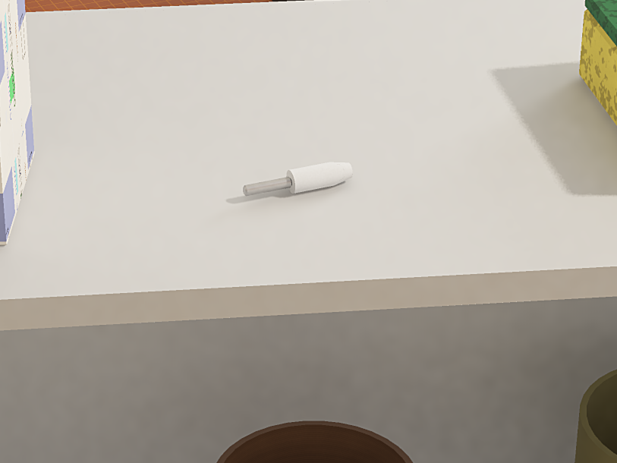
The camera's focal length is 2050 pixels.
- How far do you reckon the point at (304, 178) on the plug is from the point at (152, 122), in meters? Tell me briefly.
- Around 0.081 m.
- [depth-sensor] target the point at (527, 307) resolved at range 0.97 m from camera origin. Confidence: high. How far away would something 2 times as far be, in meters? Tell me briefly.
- It works out to 1.94 m.
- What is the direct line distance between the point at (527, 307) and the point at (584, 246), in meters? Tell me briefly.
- 0.266 m
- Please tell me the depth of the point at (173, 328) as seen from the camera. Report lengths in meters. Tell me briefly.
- 0.952 m.
